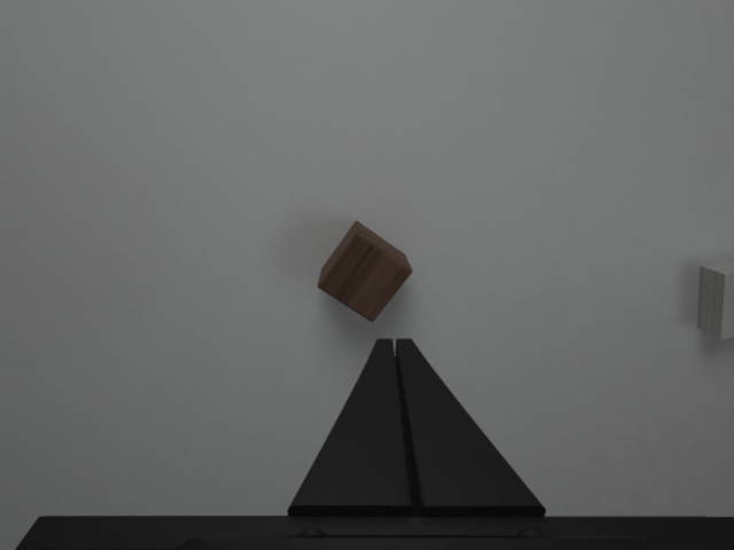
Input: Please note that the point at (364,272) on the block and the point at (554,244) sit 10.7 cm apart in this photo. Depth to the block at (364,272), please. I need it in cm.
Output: 18.1 cm.
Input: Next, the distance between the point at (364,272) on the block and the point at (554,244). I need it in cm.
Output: 10.7 cm.
